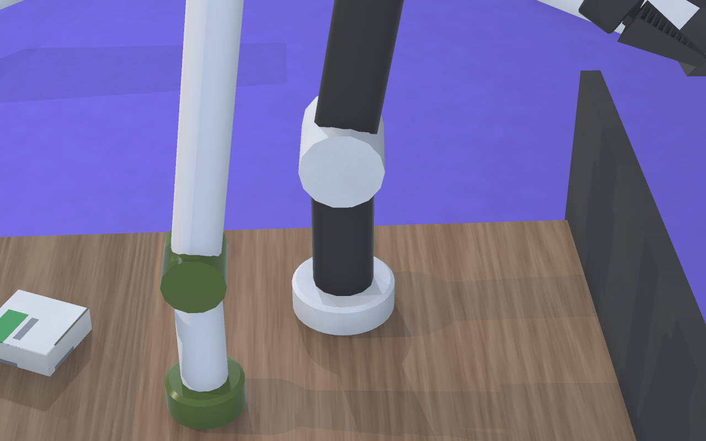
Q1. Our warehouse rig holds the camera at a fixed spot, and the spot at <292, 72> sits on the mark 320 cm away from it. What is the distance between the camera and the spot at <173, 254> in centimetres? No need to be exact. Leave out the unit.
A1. 109

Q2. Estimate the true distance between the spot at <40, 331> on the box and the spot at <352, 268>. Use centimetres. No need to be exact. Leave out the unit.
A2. 30

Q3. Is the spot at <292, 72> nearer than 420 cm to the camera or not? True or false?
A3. True

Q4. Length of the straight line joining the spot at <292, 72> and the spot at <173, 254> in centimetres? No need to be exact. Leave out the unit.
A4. 214

